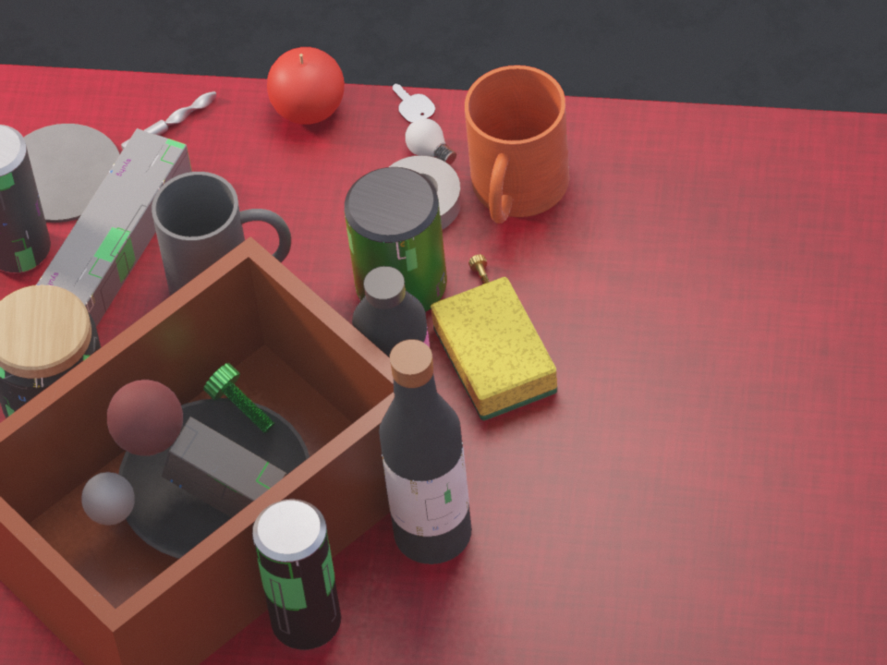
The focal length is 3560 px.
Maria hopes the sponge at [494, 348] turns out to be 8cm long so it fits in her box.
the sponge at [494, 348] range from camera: 277cm
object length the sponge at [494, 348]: 10cm
